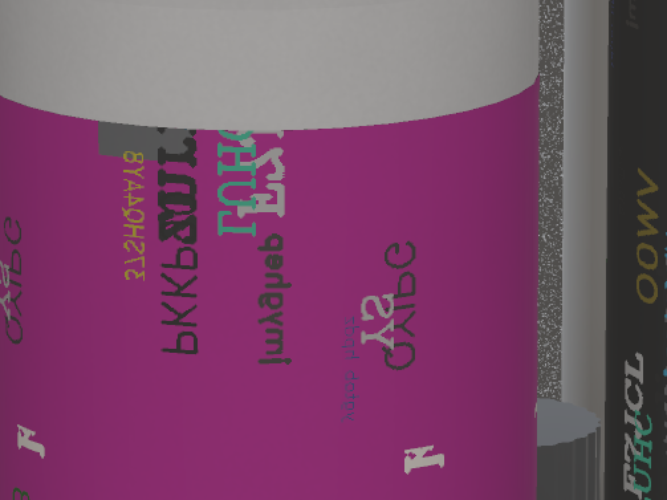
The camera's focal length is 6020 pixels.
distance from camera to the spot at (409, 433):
27.5 inches
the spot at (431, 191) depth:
27.3 inches
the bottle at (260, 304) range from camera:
27.2 inches
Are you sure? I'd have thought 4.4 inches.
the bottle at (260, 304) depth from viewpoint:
27.2 inches
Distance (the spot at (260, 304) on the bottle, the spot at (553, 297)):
103.6 inches
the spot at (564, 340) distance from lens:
32.9 inches
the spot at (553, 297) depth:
130.7 inches
